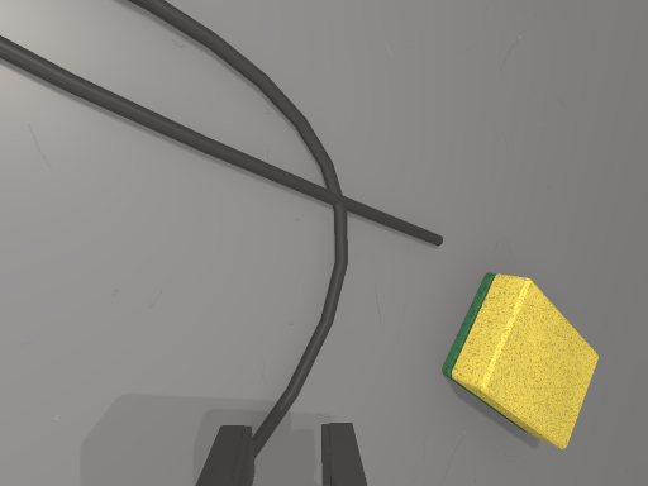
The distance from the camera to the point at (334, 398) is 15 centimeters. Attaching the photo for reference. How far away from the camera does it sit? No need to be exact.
15 centimeters
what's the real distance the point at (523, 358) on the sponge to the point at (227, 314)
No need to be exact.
13 centimeters
